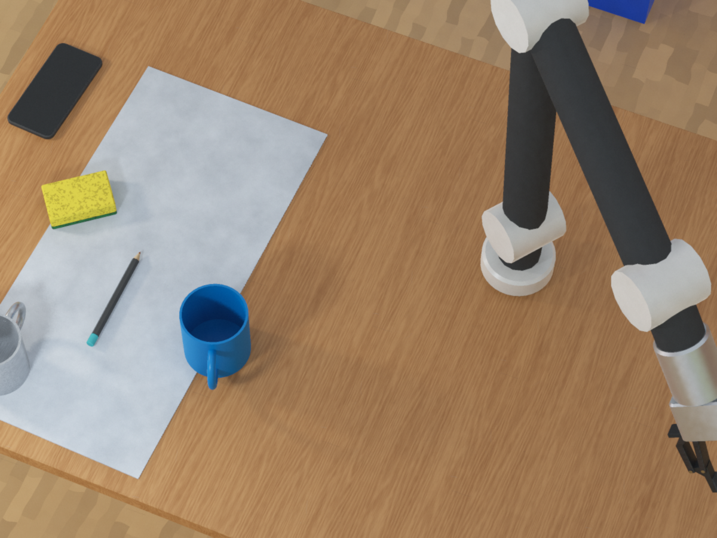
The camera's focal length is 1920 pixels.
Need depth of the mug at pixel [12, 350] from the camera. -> around 2.42 m
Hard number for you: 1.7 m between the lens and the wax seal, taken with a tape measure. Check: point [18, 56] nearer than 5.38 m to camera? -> yes
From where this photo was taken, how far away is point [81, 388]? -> around 2.4 m
